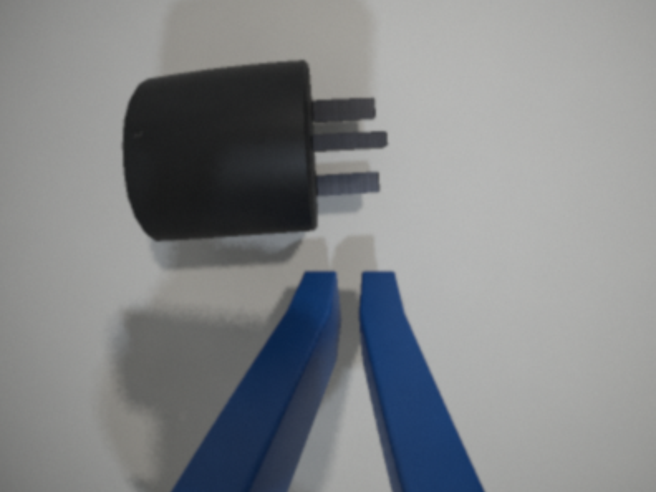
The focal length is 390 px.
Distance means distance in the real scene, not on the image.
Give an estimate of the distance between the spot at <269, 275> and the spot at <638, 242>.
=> Approximately 155 millimetres.
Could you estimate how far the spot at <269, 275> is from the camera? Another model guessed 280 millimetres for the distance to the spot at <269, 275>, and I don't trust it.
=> Approximately 132 millimetres.
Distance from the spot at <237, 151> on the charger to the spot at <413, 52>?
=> Approximately 76 millimetres.
